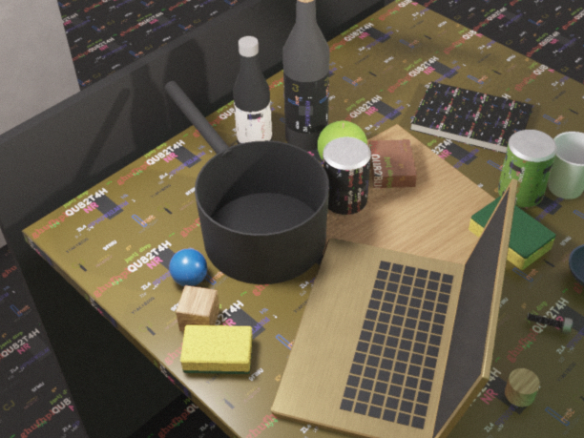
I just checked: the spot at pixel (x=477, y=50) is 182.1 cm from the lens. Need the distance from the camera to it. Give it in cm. 182.1
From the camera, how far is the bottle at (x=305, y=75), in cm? 147.5
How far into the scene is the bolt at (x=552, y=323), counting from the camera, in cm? 130.2
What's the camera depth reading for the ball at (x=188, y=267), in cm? 133.9
